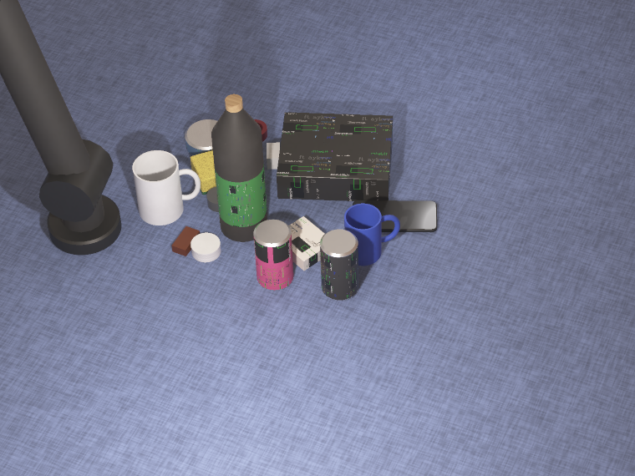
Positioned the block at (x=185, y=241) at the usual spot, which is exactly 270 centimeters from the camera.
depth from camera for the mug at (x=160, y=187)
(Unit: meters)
2.68 meters
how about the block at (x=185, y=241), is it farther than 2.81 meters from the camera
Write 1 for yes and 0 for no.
0
